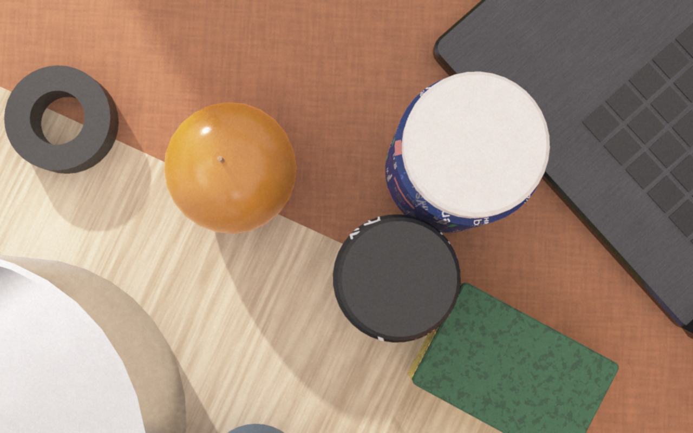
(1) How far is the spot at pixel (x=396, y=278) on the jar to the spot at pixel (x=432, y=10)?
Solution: ~19.3cm
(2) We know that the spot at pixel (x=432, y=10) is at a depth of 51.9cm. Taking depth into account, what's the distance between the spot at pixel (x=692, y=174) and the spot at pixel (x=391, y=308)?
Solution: ~21.7cm
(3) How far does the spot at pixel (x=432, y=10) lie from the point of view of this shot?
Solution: 51.9cm
